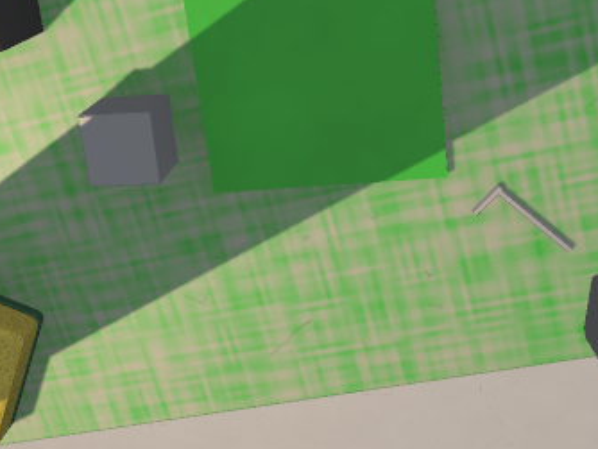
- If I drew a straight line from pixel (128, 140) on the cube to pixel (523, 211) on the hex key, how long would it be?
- 16.5 cm.
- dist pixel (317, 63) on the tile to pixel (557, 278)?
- 13.7 cm.
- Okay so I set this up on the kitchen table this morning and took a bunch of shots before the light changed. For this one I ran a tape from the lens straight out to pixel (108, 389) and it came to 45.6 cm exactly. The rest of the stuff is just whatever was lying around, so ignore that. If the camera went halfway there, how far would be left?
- 22.8 cm.
